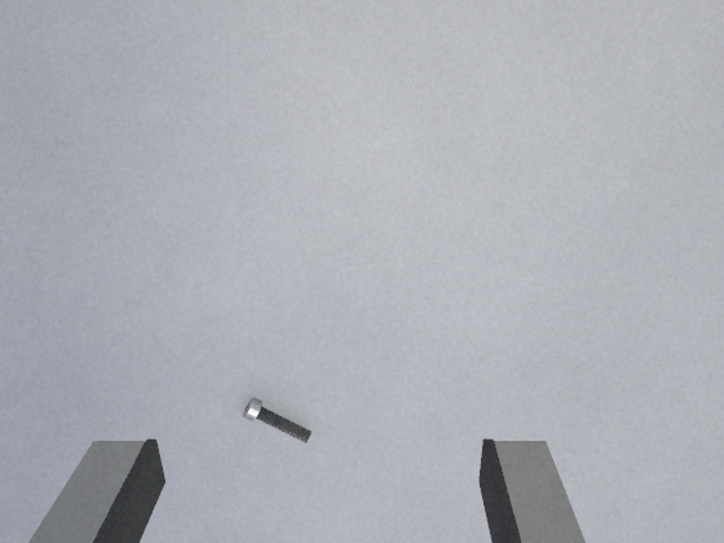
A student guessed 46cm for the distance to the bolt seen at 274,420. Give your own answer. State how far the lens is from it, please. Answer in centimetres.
About 20.2cm.

